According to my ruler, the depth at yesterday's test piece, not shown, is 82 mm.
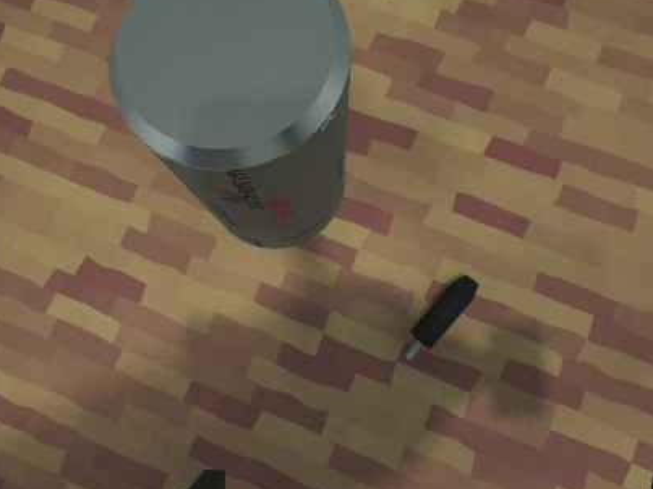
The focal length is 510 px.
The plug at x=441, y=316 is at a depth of 229 mm.
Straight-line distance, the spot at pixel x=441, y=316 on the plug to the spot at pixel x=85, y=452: 176 mm.
